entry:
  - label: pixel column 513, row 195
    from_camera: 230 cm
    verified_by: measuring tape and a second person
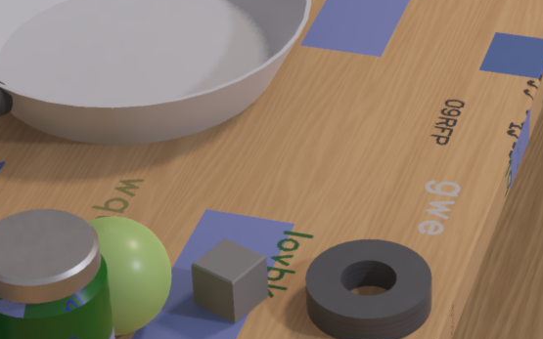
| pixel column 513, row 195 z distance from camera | 230 cm |
